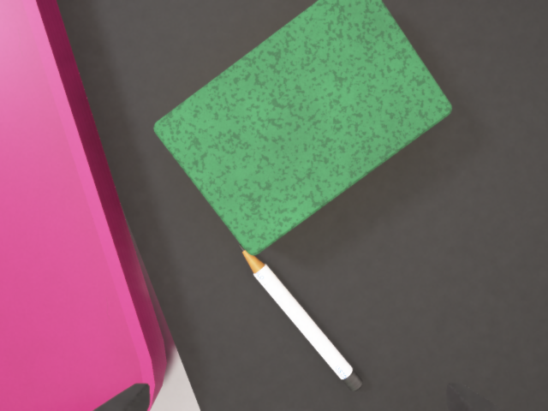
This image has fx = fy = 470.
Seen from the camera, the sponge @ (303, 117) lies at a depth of 7.7 in.
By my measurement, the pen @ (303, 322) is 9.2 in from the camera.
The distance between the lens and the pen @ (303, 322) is 9.2 in.
